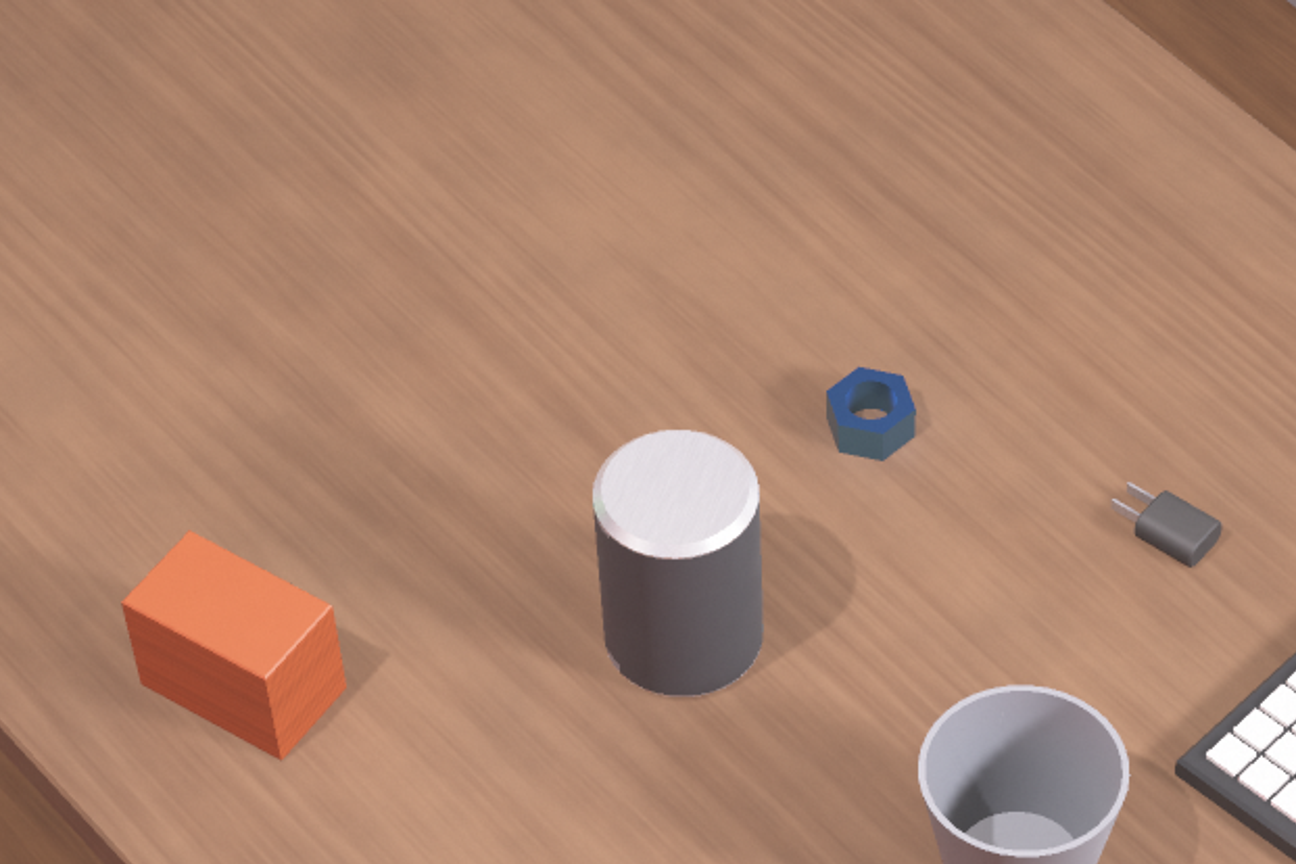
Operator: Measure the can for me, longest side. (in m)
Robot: 0.12
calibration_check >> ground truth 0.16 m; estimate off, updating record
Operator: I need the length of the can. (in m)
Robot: 0.16
